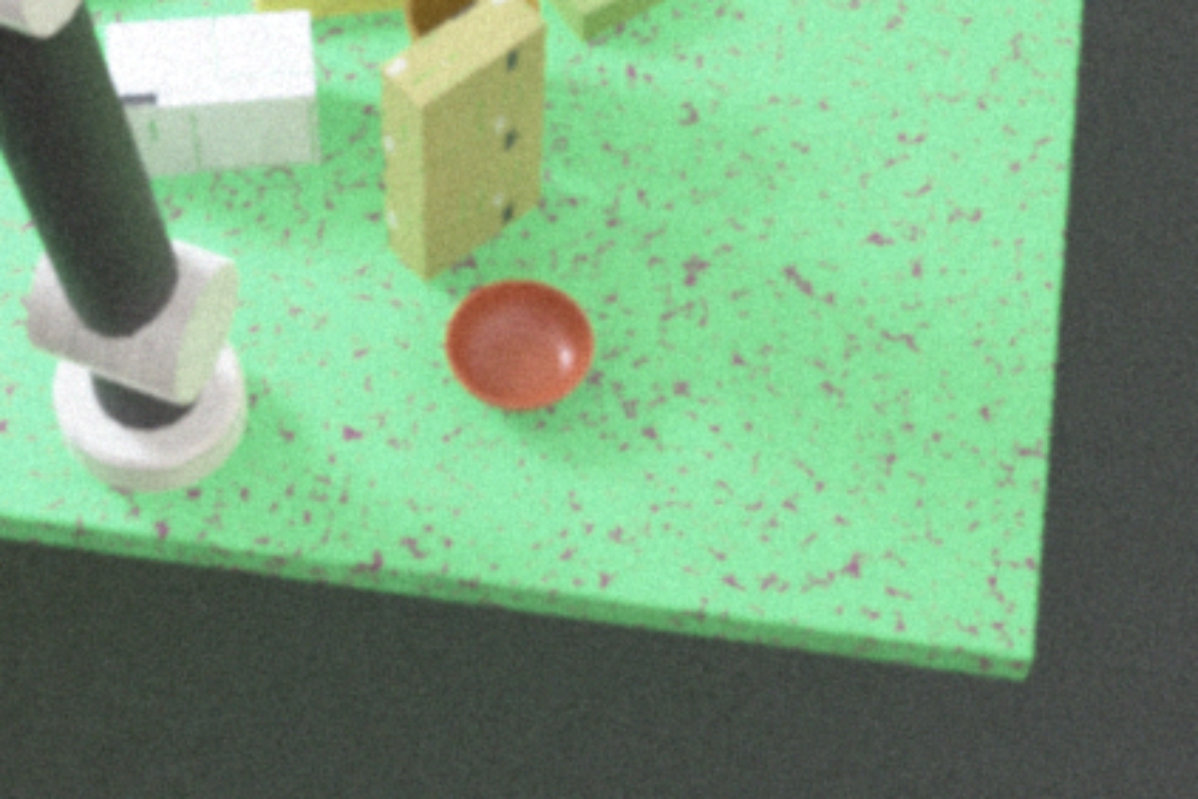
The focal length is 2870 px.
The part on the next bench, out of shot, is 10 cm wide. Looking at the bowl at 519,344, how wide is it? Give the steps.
Depth ~ 168.0 cm
Opposite edges: (457, 375), (584, 312)
Apparent size = sqrt((584 - 457)**2 + (375 - 312)**2) = 142 px
Real size = depth * apparent size / focal length = 168.0 * 142 / 2870 = 8.3 cm
